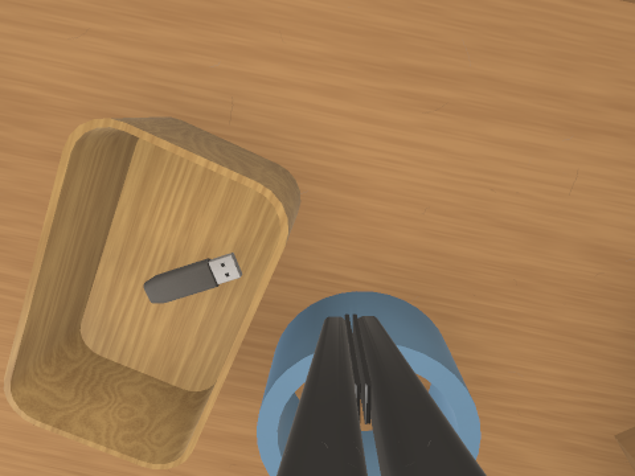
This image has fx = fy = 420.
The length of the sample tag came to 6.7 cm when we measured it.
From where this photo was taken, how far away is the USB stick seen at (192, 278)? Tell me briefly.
The camera is 19.7 cm from the USB stick seen at (192, 278).

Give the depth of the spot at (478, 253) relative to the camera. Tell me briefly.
I'd say 20 cm.

